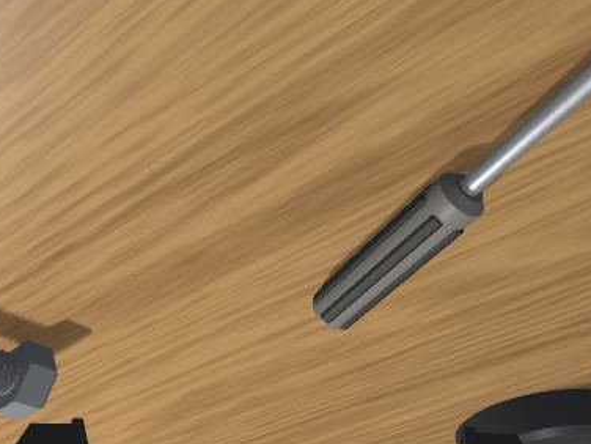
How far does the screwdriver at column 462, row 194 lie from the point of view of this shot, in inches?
7.7 inches

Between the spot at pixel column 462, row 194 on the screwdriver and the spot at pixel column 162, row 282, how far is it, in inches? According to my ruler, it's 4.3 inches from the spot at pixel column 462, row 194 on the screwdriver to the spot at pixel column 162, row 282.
4.3 inches

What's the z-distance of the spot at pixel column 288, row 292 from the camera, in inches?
10 inches

